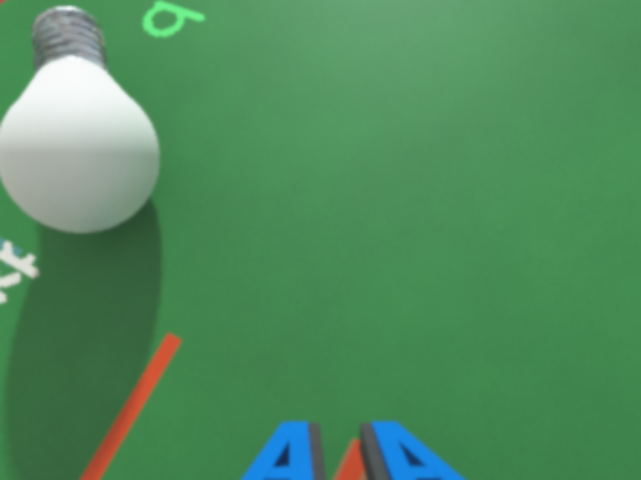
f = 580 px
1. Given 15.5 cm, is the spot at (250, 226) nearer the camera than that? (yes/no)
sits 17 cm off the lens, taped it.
no
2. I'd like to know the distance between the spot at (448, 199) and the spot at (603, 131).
The Euclidean distance from the spot at (448, 199) to the spot at (603, 131) measures 4.6 cm.
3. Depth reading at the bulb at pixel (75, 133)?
The range from the camera to the bulb at pixel (75, 133) is 14.2 cm.
